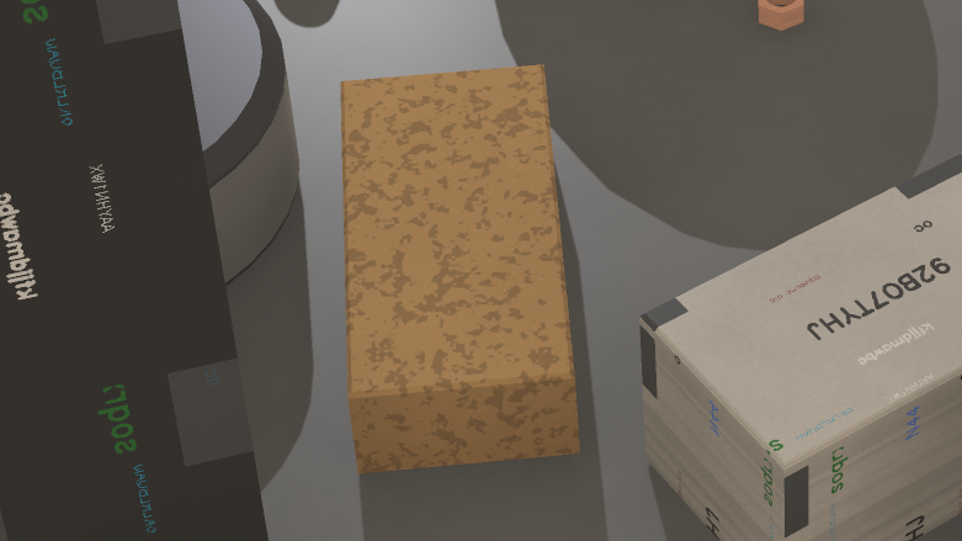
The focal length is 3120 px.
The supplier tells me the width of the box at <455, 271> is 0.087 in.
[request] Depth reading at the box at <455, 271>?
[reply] 22.8 in.
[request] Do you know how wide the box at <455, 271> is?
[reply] It looks closer to 1.6 in, so I'd double-check that 0.087 in.
